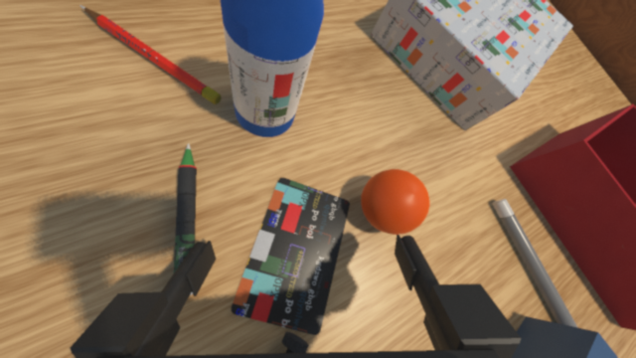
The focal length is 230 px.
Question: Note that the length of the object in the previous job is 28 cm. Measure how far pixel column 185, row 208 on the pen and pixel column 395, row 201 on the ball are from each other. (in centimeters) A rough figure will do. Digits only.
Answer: 12

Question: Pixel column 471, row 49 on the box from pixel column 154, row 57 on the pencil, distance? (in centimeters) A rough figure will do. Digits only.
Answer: 23

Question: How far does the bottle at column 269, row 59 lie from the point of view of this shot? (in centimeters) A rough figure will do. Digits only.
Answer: 10

